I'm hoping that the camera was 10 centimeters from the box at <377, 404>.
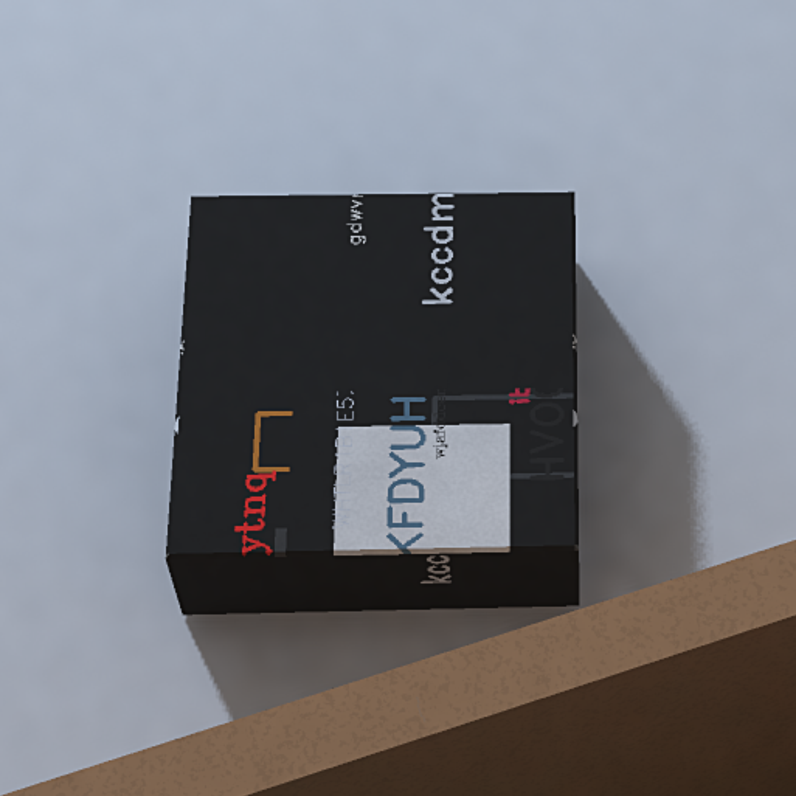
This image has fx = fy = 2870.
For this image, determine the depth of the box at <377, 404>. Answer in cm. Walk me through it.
Actual size ≈ 7.9 cm
Edge pixels: (177, 405), (576, 400)
Apparent size = √((576 − 177)² + (405 − 400)²) = 399 px
Depth = focal length × actual size ÷ apparent size = 2870 × 7.9 ÷ 399 = 56.8 cm
